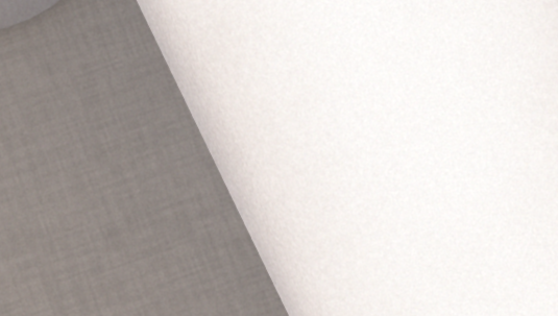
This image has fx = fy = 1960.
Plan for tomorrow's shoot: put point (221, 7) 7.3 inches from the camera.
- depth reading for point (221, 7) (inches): 9.4
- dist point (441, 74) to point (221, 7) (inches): 1.1
